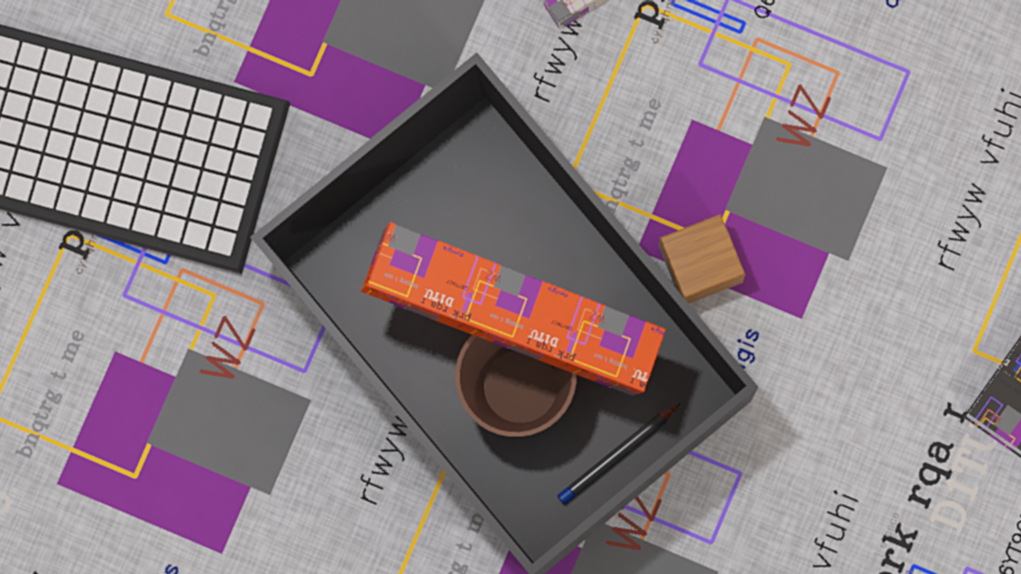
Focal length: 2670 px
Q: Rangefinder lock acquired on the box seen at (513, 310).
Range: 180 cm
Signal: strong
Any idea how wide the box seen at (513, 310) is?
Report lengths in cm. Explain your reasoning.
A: Distance ≈ 180.0 cm, as given
Opposite edges: (500, 344), (527, 275)
Size in pixels = √((527 − 500)² + (344 − 275)²) = 74 px
Actual size = distance × size in pixels ÷ focal length = 180.0 × 74 ÷ 2670 = 5.0 cm
